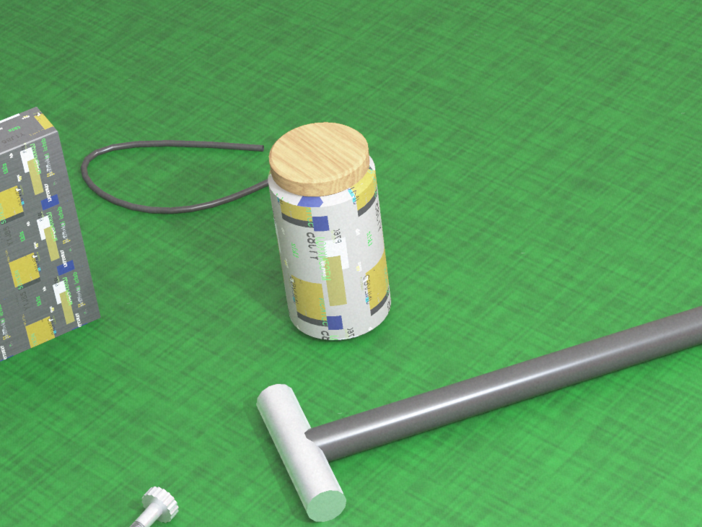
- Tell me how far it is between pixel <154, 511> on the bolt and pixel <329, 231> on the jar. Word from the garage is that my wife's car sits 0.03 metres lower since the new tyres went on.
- The distance from pixel <154, 511> on the bolt to pixel <329, 231> on the jar is 0.22 metres.
